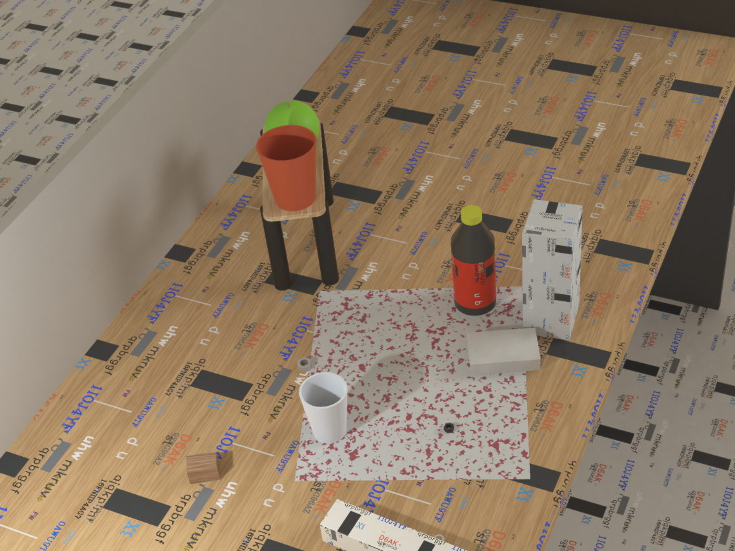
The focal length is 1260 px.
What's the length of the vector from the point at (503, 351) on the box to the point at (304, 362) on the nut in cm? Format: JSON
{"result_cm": 29}
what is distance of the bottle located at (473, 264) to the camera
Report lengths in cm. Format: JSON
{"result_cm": 182}
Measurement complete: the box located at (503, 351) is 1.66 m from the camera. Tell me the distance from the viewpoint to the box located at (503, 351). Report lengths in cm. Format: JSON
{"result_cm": 166}
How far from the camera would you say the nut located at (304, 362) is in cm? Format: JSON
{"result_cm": 170}
